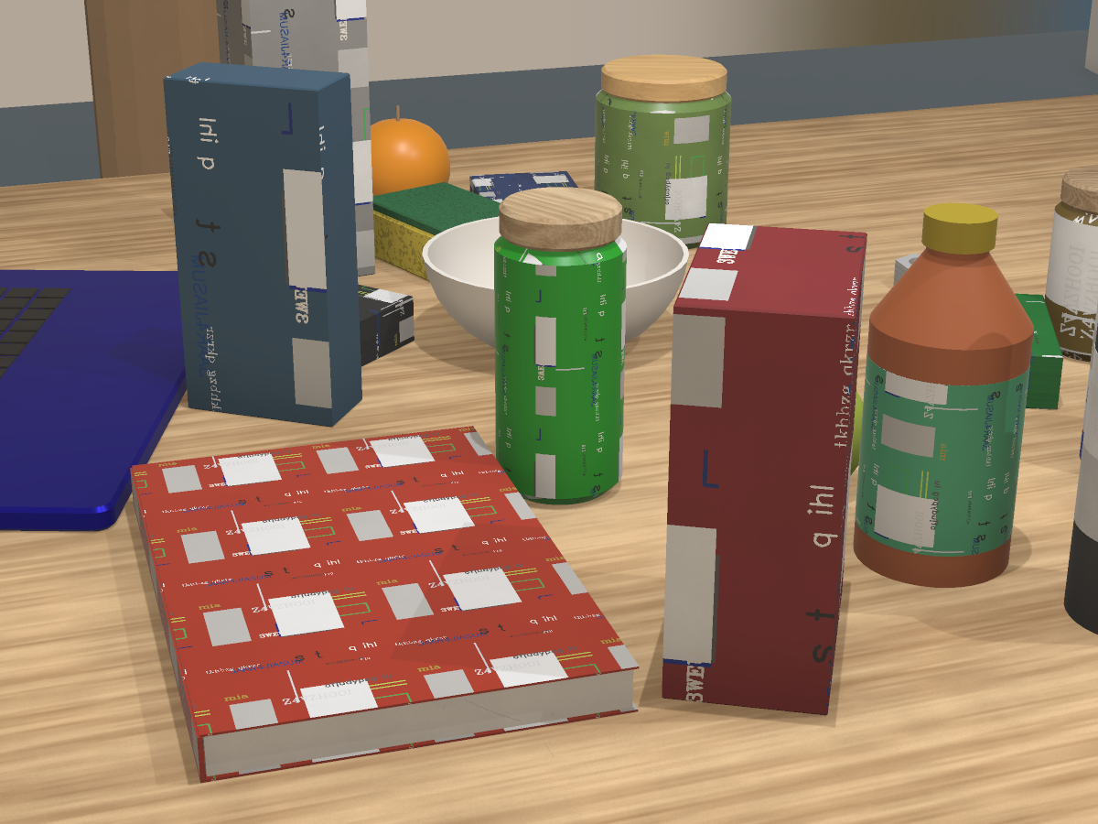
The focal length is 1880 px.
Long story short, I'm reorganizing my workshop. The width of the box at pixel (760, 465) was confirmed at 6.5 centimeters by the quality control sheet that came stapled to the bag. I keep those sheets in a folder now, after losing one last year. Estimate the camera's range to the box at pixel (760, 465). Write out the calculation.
Actual span ≈ 6.5 cm (from the question)
Edge pixels: (669, 461), (850, 474)
Span in the image = √((850 - 669)² + (474 - 461)²) = 181 px
Depth = focal length × actual span / span in the image = 1880 × 6.5 / 181 = 67.5 cm
